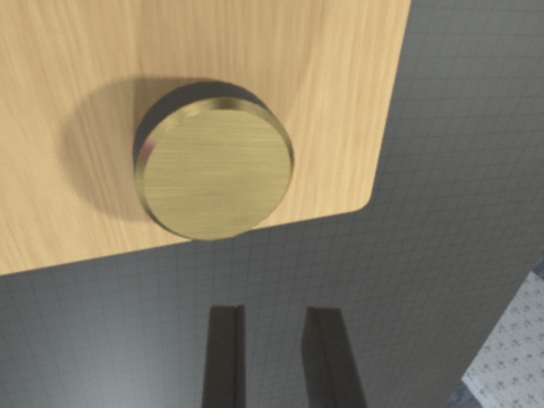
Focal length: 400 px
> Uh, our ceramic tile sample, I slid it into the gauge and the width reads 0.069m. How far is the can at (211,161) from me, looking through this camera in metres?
It's roughly 0.197m from the lens.
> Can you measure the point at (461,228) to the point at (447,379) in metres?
My estimate is 0.267m.
